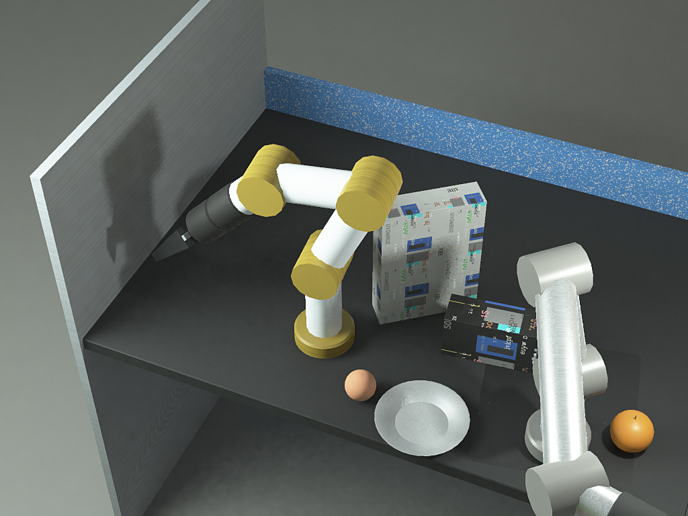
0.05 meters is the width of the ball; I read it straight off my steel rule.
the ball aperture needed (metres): 0.05
